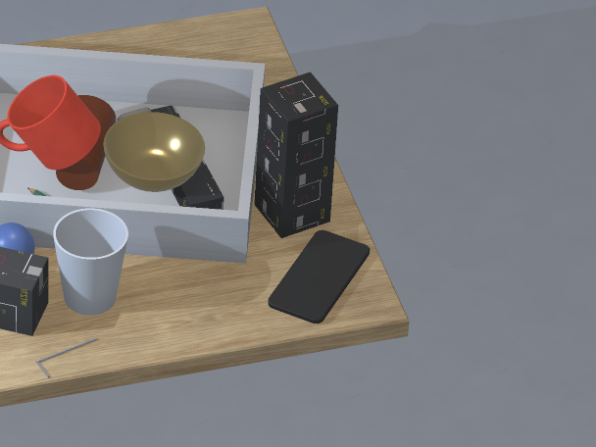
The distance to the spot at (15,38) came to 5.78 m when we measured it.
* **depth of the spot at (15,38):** 5.78 m.
